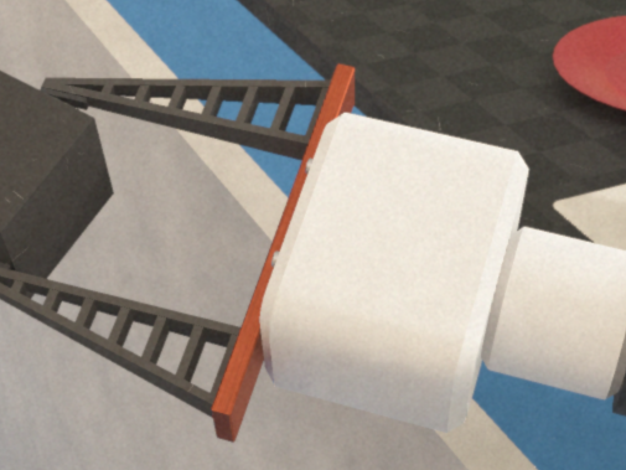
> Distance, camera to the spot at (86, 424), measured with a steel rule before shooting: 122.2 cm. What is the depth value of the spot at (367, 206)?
52.2 cm
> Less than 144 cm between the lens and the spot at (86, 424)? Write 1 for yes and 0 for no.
1
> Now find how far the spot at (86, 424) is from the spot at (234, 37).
223.9 cm
